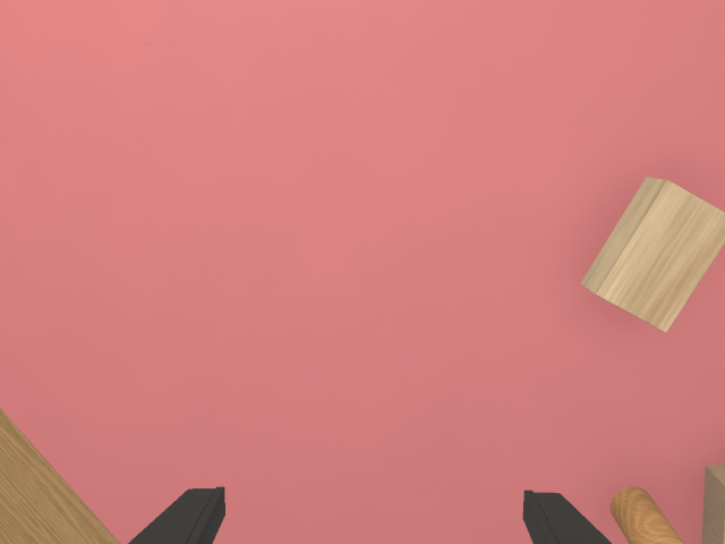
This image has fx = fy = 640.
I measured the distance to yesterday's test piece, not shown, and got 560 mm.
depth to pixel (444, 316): 412 mm.
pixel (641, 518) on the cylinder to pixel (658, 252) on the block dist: 170 mm.
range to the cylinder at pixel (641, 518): 395 mm.
